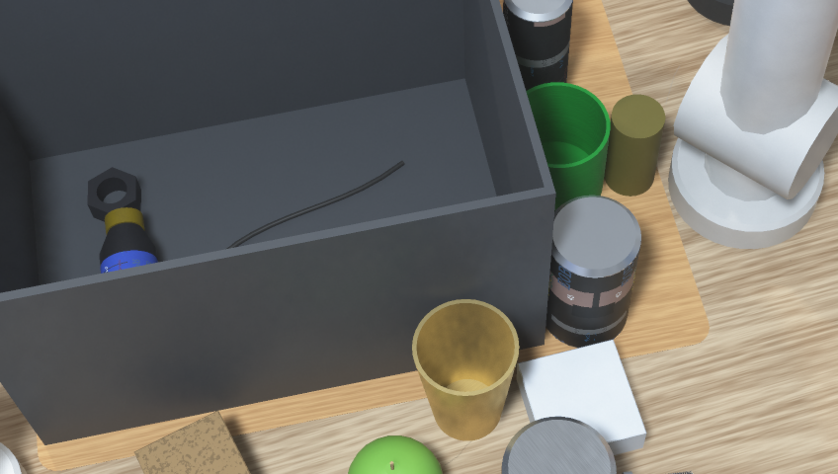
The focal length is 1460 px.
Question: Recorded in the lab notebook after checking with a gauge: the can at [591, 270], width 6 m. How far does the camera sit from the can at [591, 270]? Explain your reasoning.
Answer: 6 m can't be right, so I'll go by the picture.
True size ≈ 6.0 cm
Endpoints: (551, 269), (634, 275)
Size in the image = sqrt((634 - 551)^2 + (275 - 269)^2) = 83 px
Depth = focal length * true size / size in the image = 1460 * 6.0 / 83 = 105.5 cm
